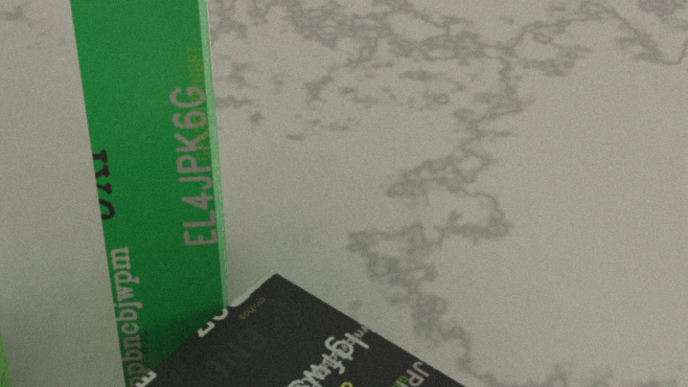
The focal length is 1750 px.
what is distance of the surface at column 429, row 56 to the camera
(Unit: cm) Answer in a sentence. Along the camera's viewing axis, the surface at column 429, row 56 is 75 cm out.
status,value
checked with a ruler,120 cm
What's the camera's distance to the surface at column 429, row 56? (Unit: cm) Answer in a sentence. The camera depth at the surface at column 429, row 56 is 120 cm.
